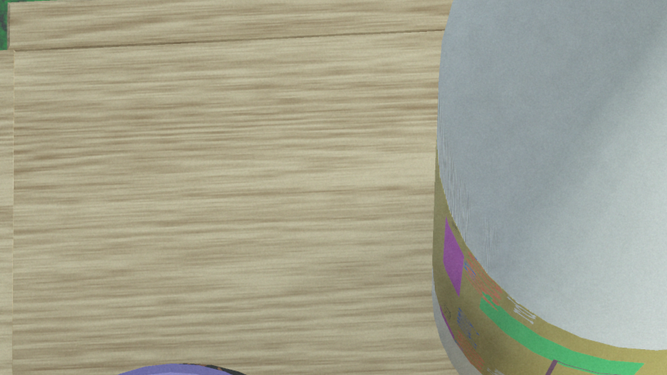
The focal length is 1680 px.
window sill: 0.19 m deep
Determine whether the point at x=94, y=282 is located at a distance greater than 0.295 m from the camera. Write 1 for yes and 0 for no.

1

